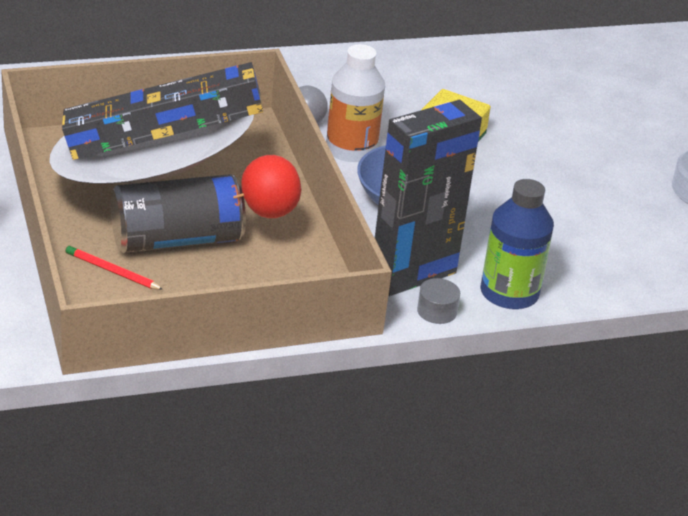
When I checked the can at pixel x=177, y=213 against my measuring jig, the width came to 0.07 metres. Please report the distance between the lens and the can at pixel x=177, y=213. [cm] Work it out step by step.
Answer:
True span ≈ 7.0 cm, as given
Opposite edges: (174, 179), (181, 246)
Span in pixels = √((181 − 174)² + (246 − 179)²) = 67 px
Focal length ≈ 1630 px
Distance from the camera = focal length × true span ÷ span in pixels = 1630 × 7.0 ÷ 67 = 170.3 cm
